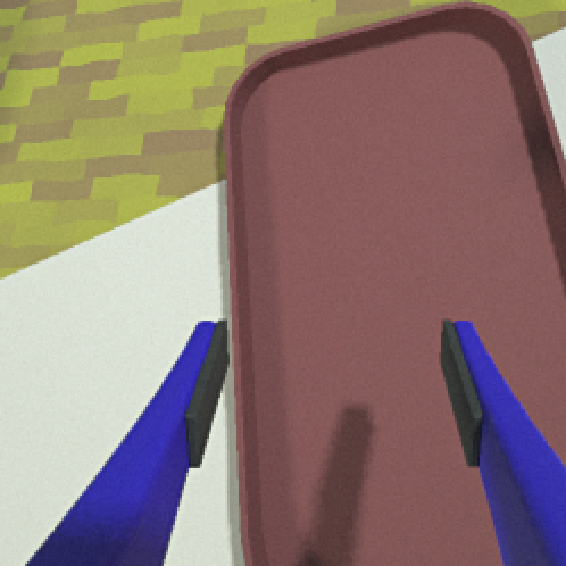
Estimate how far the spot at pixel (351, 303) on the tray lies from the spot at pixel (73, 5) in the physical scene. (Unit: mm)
176 millimetres
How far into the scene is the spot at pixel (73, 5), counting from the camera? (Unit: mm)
The spot at pixel (73, 5) sits about 252 millimetres away.
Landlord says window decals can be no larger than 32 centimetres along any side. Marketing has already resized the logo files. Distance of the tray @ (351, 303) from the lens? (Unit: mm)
184 millimetres, roughly.
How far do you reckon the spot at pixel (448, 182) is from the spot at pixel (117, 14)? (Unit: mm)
Roughly 154 millimetres in a straight line.
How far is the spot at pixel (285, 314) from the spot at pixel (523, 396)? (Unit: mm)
About 69 millimetres apart.
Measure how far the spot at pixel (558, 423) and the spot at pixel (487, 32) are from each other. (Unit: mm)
My estimate is 114 millimetres.
